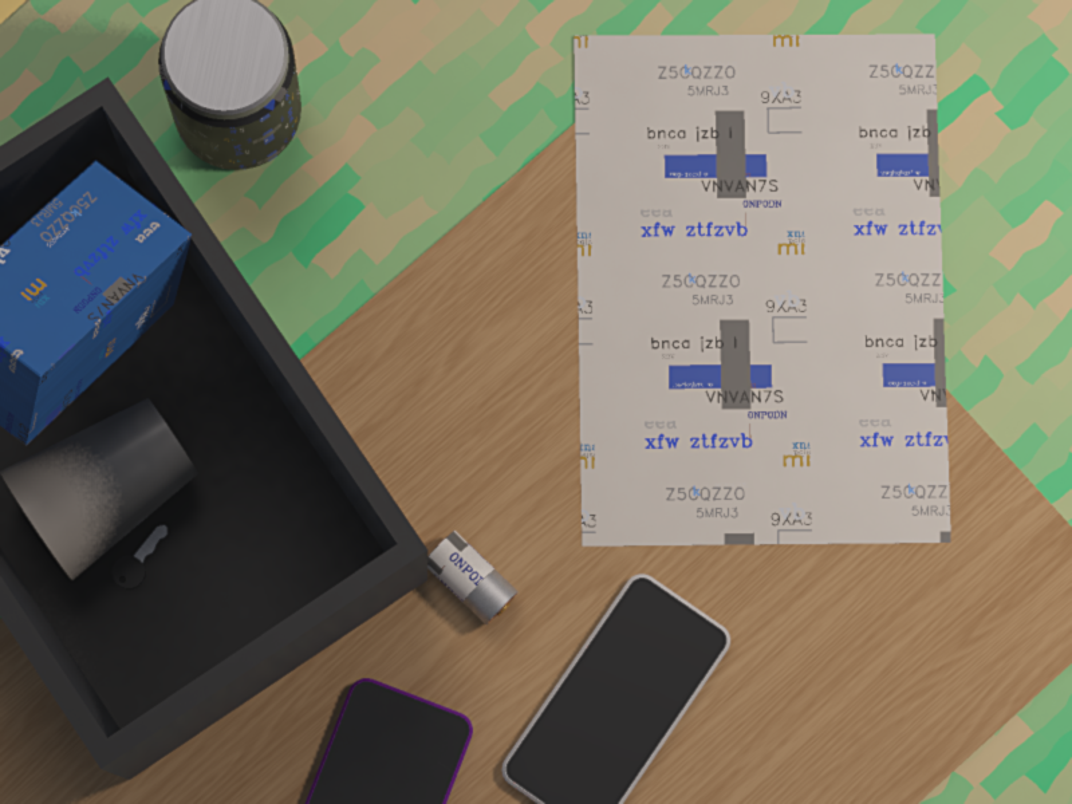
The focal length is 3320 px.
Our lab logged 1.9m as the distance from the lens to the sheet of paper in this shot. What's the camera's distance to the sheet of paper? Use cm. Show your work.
Depth ≈ 190.0 cm, as given
So the depth is 190.0 cm.
